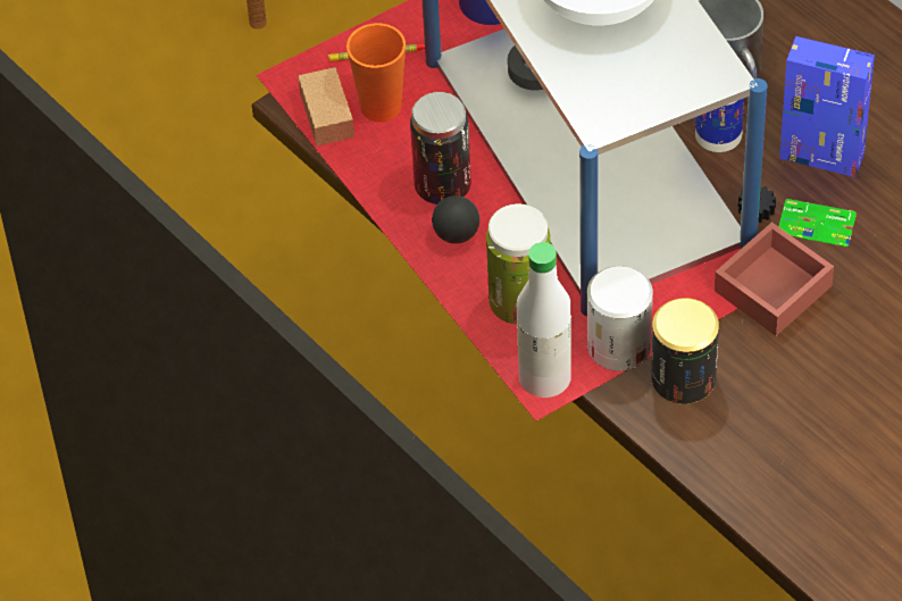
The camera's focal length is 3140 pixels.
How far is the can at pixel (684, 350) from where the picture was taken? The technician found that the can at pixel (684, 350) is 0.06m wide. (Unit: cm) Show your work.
True size ≈ 6.0 cm (your figure)
Endpoints: (653, 350), (717, 352)
Size in the image = √((717 - 653)² + (352 - 350)²) = 64 px
Depth = focal length × true size / size in the image = 3140 × 6.0 / 64 = 294.4 cm
